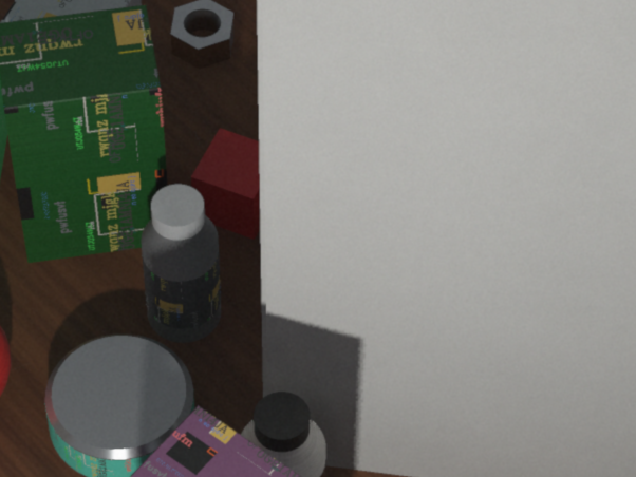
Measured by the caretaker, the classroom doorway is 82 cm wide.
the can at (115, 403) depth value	132.6 cm.
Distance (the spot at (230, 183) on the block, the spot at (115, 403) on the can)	16.6 cm.
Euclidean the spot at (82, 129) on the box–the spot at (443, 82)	33.6 cm.
